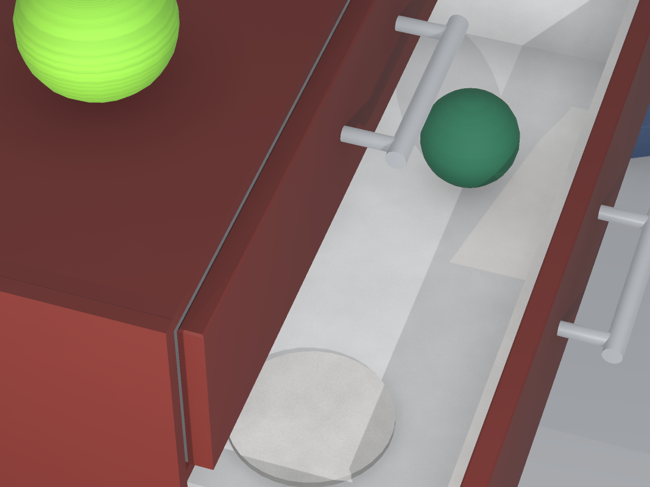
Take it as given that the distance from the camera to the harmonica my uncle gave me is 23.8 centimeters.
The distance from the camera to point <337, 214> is 116.3 centimeters.
